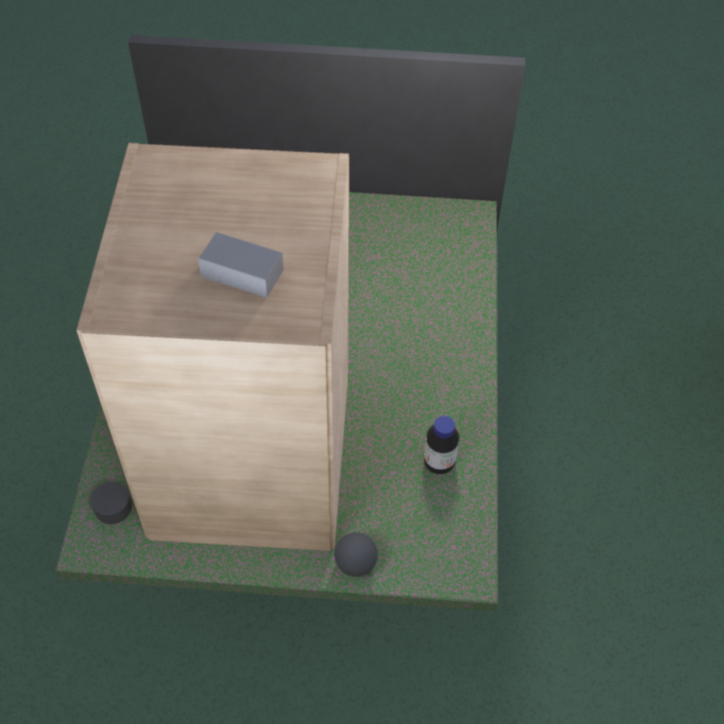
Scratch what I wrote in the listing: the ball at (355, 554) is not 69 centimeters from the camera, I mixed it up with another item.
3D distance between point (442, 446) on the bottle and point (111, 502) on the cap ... 48 centimeters
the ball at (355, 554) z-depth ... 142 centimeters
